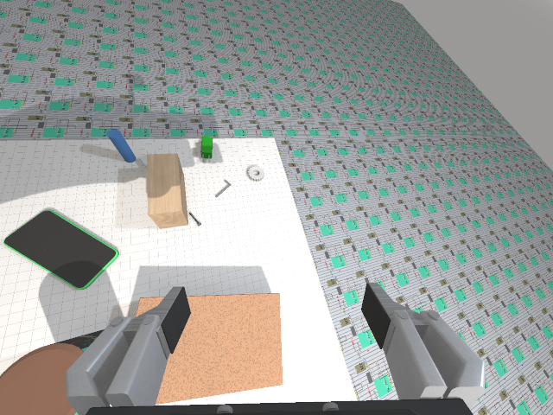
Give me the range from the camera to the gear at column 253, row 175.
approximately 44.3 centimeters
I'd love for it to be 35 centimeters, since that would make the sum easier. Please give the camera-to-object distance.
approximately 44.3 centimeters
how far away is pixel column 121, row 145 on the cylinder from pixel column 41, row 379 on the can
approximately 32.7 centimeters
